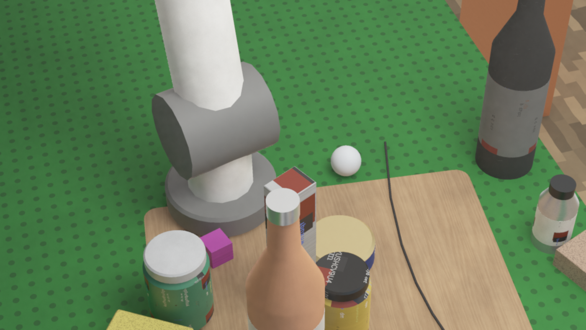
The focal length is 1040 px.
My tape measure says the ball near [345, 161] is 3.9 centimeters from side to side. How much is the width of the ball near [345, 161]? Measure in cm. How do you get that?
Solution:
Physical span ≈ 3.9 cm (from the question)
So the width is 3.9 cm.
